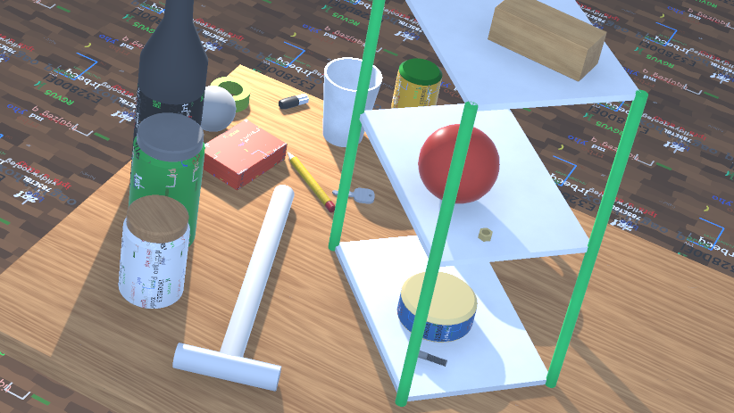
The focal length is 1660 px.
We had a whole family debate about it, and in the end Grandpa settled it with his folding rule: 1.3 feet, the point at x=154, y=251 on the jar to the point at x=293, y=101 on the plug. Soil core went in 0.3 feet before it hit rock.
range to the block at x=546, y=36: 4.6 feet
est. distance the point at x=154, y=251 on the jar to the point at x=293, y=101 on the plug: 1.3 feet
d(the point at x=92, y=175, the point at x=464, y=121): 5.4 feet
